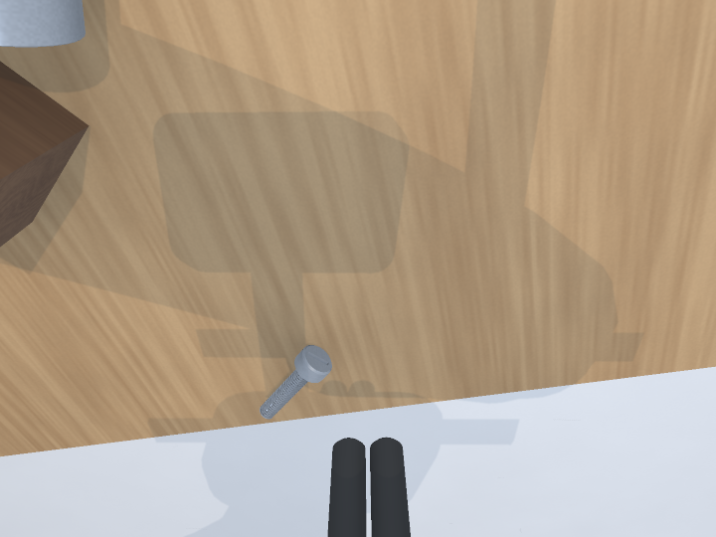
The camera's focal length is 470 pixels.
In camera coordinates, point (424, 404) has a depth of 17 centimetres.
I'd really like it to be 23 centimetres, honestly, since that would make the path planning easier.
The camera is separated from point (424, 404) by 17 centimetres.
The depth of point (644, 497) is 19.8 centimetres.
